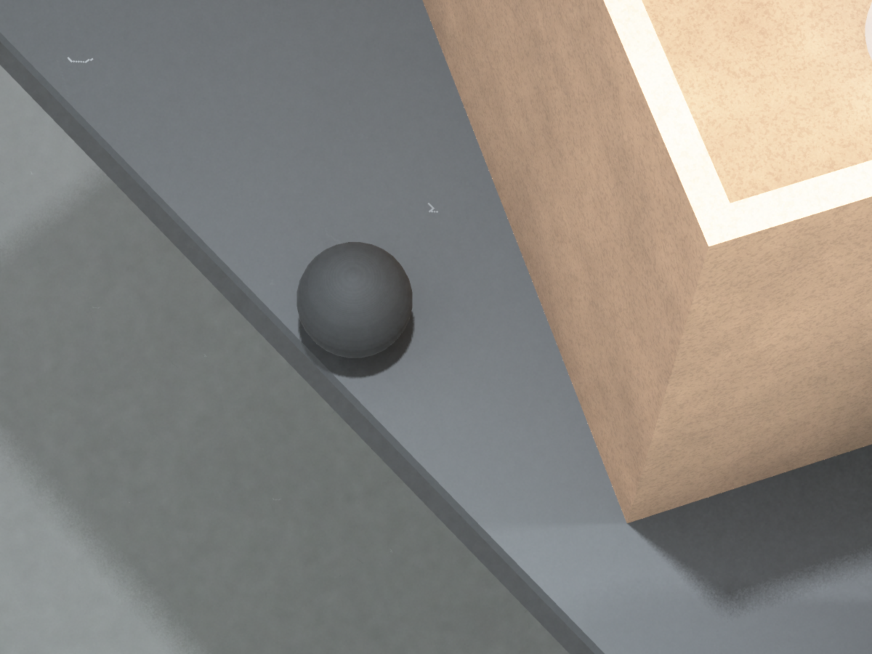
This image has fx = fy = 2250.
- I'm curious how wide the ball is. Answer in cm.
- 3.9 cm
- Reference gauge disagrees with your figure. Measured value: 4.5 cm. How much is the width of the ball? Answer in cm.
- 4.5 cm
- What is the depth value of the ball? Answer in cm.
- 87 cm
